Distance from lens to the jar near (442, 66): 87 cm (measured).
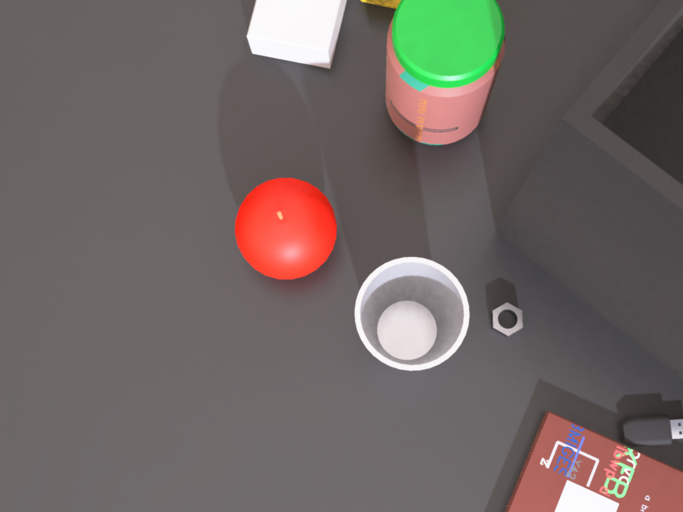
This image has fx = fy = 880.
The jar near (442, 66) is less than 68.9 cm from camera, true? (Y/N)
N

